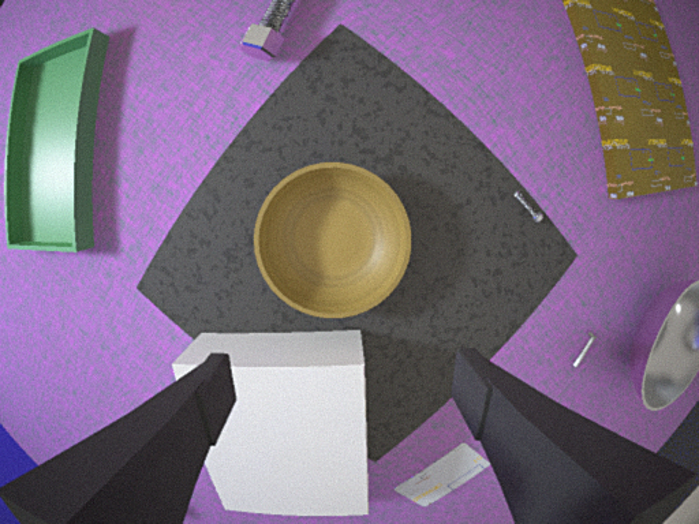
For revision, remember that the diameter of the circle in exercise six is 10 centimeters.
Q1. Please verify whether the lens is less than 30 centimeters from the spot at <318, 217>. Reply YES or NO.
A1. YES

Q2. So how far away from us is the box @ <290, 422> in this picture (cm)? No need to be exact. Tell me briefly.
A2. About 19 centimeters.

